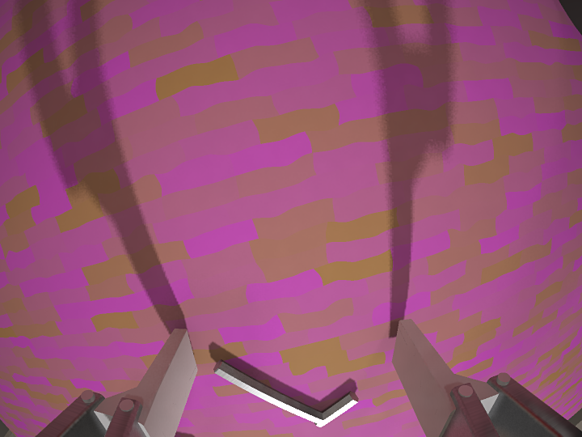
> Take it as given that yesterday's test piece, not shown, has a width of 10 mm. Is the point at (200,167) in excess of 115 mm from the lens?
no
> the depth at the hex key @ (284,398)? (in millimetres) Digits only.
115
